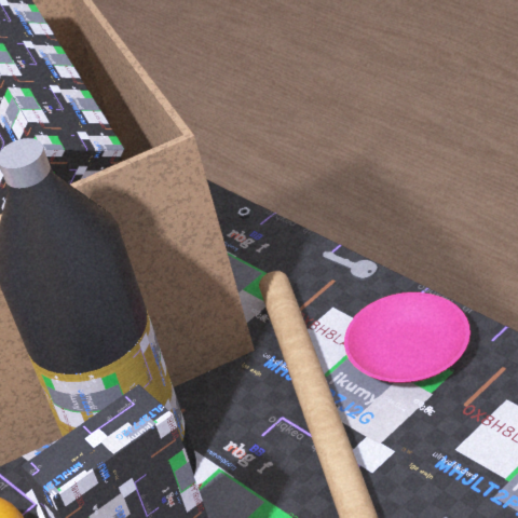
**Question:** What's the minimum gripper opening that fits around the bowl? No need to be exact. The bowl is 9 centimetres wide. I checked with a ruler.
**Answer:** 9 centimetres

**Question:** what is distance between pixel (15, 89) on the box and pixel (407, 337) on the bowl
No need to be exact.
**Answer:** roughly 34 centimetres

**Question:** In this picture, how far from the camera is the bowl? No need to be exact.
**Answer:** roughly 111 centimetres

